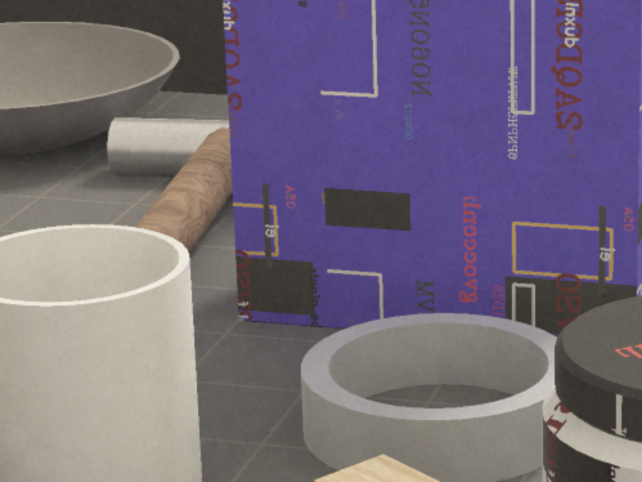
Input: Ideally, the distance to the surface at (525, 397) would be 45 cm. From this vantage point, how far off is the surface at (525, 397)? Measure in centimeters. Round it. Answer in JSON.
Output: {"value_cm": 73}
